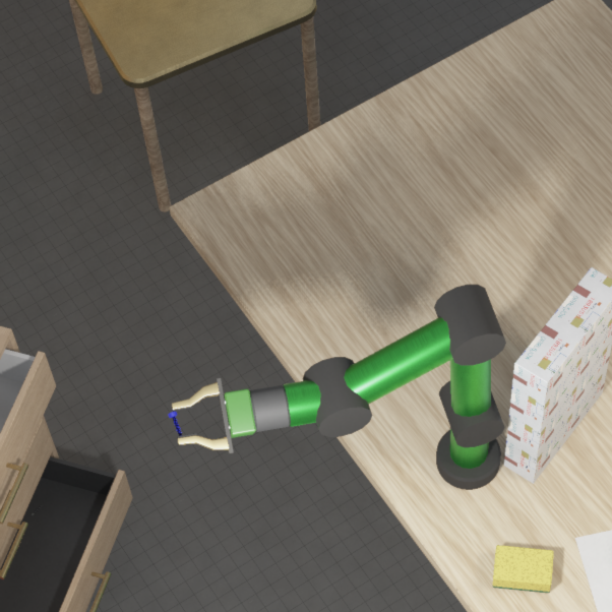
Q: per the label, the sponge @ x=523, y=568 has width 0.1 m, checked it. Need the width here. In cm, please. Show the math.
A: Actual size ≈ 10.0 cm (given)
Answer: 10.0 cm
